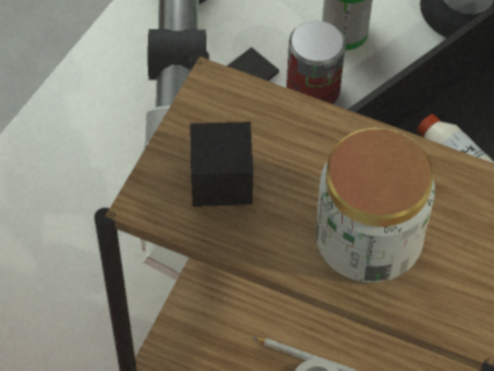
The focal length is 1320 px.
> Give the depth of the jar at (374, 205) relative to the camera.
36.2 inches.
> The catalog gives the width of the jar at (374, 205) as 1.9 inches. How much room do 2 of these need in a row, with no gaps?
3.8 inches.
